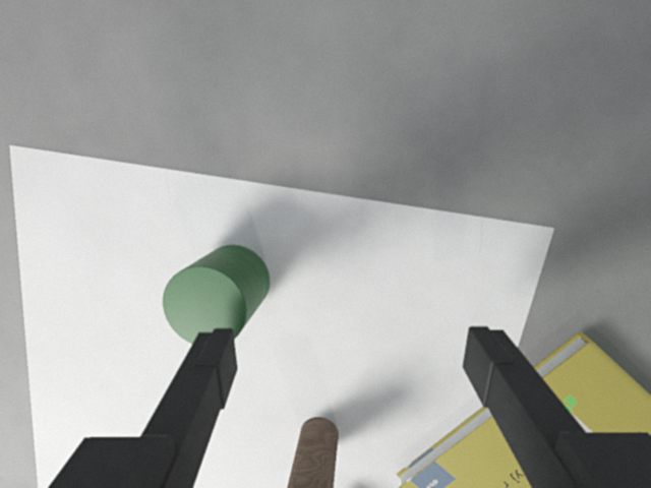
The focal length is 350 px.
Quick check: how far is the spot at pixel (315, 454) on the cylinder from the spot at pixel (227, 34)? About 21.7 cm.
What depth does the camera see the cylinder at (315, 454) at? About 18.6 cm.
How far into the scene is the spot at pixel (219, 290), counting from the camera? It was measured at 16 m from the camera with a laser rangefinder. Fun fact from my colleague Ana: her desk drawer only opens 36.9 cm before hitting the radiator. 16 m can't be right. It looks like about 15.6 cm.
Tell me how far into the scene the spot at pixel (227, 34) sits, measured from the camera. About 16.9 cm.
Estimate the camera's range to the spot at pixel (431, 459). About 20.5 cm.
